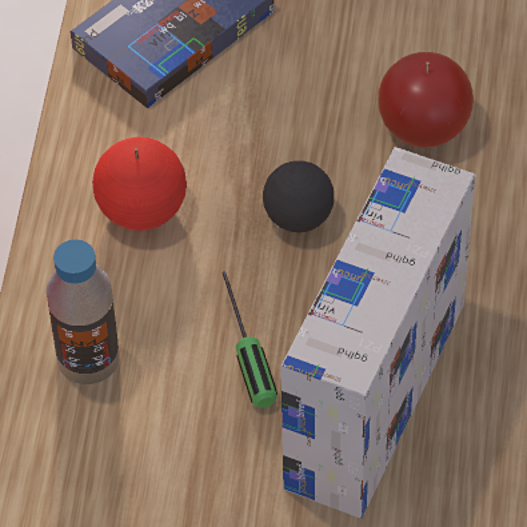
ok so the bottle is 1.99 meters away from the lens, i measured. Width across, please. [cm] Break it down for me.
Depth = 199.0 cm (as stated)
Opposite edges: (49, 316), (114, 307)
Apparent size = sqrt((114 - 49)^2 + (316 - 307)^2) = 66 px
Focal length: about 2480 px
Real size = depth * apparent size / focal length = 199.0 * 66 / 2480 = 5.3 cm
